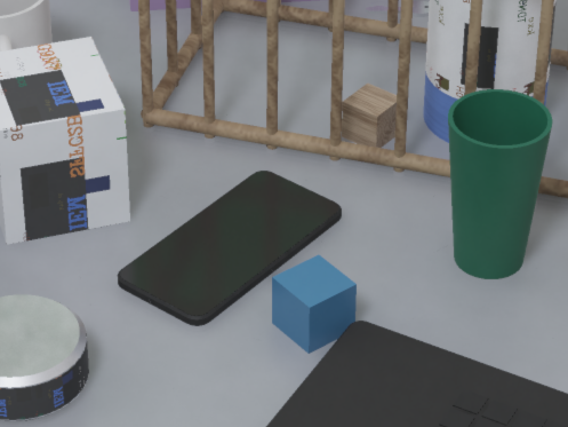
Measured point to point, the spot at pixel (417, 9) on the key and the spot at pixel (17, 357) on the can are 52 centimeters apart.
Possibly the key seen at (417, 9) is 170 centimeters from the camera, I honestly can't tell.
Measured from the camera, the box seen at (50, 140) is 133 centimeters away.
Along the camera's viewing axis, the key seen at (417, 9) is 161 centimeters out.
